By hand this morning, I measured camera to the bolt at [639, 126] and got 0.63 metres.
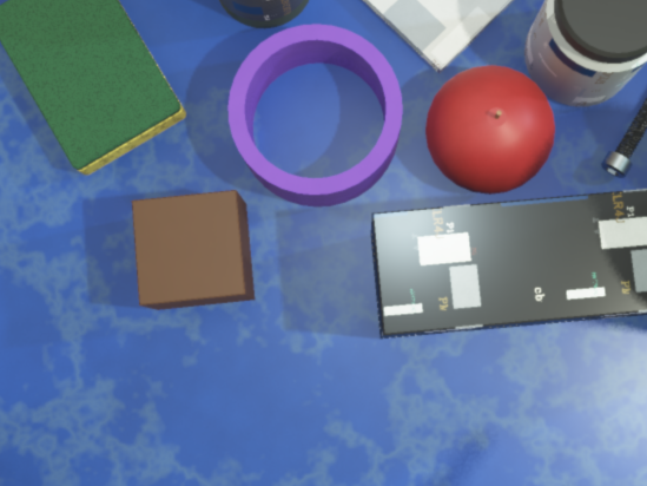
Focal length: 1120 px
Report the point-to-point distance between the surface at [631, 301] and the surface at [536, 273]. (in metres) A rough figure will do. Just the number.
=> 0.05
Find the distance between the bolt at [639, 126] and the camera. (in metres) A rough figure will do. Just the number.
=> 0.63
